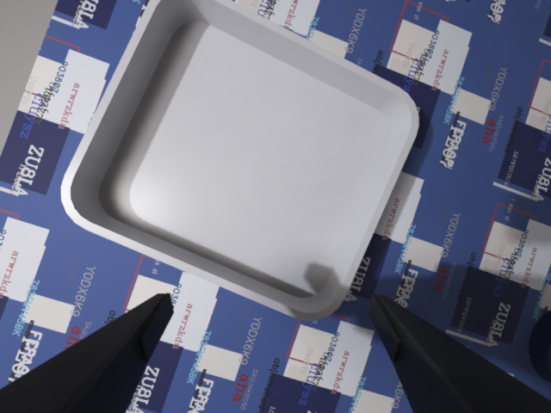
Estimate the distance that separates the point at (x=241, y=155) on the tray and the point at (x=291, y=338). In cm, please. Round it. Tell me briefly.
Just about 19 cm.
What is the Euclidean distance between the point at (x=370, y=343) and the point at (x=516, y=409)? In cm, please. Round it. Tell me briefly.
My estimate is 19 cm.
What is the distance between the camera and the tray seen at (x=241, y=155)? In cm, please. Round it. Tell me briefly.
Estimated at 22 cm.
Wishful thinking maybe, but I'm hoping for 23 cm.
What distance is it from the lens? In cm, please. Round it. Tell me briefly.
Maybe 22 cm.
